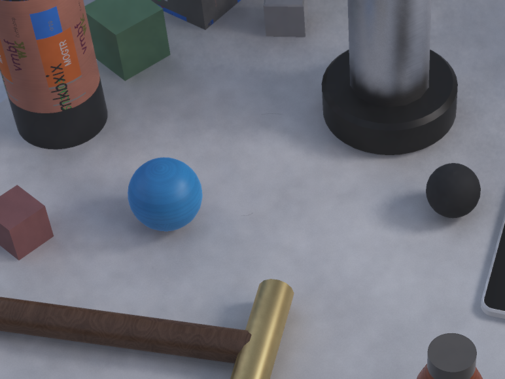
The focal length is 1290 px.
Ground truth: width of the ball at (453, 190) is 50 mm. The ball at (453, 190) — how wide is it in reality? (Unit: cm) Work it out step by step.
Actual size ≈ 5.0 cm, as given
There's nothing to calculate: the width is 5.0 cm.
